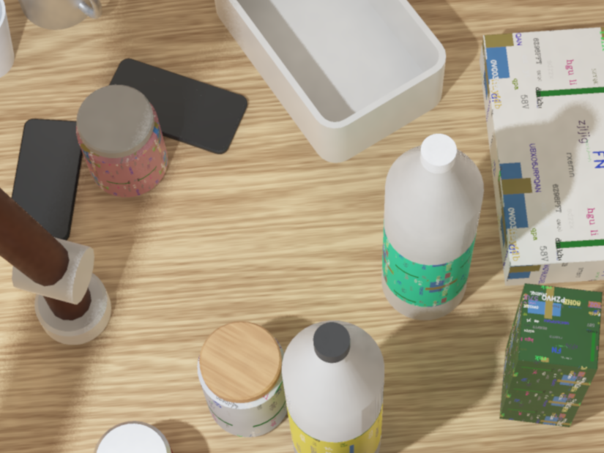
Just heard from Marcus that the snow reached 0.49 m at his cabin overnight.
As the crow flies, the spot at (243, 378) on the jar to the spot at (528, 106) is 0.4 m.
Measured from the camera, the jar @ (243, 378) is 1.4 m away.
